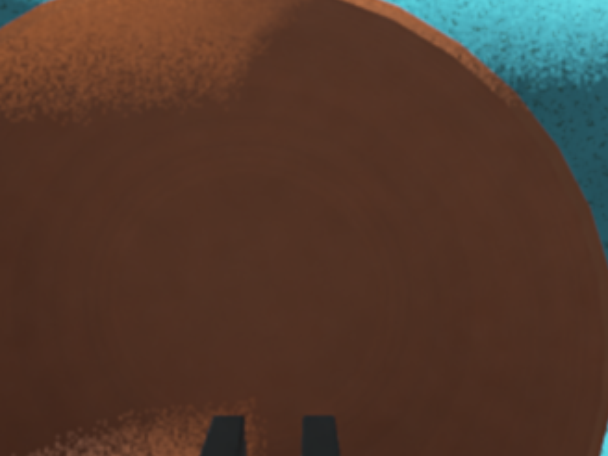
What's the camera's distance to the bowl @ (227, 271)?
0.225 metres
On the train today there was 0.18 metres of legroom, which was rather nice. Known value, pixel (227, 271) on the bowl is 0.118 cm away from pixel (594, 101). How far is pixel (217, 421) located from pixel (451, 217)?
0.099 metres
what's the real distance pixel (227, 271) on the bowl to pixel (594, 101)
About 0.118 metres, going by the photo. Is 0.118 cm a typo?
